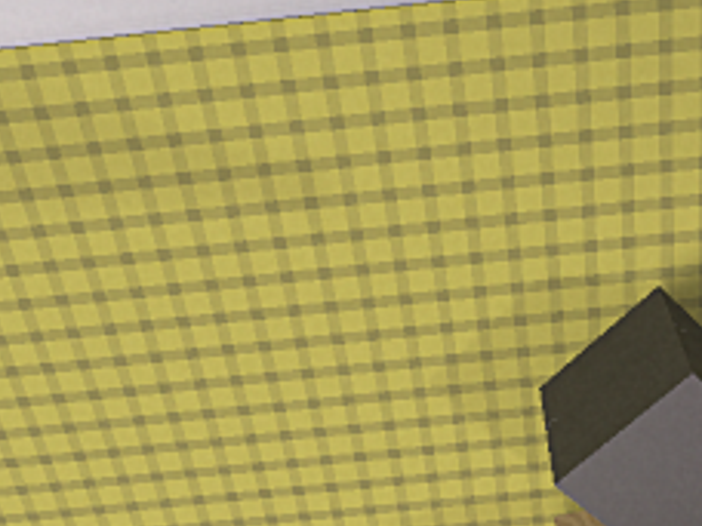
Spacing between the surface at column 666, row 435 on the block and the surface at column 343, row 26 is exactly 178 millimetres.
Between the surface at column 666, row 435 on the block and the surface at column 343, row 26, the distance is 178 millimetres.
